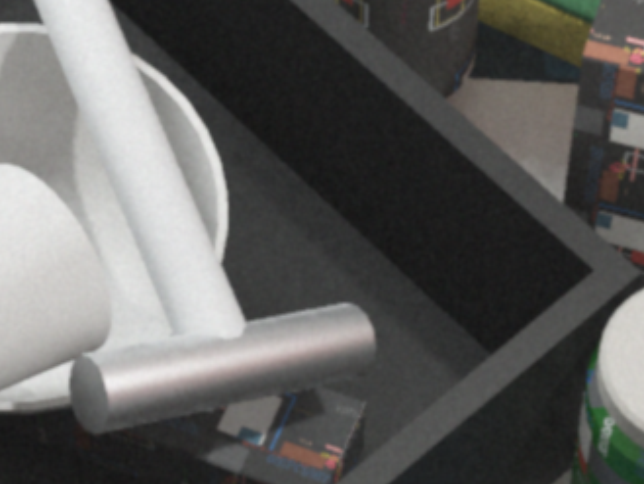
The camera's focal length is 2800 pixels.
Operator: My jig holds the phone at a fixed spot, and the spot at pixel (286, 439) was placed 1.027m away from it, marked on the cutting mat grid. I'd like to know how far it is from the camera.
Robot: According to the information above, 1.027m.
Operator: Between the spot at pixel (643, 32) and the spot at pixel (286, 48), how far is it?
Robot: 0.158m
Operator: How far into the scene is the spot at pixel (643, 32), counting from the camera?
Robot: The camera is 0.964m from the spot at pixel (643, 32).
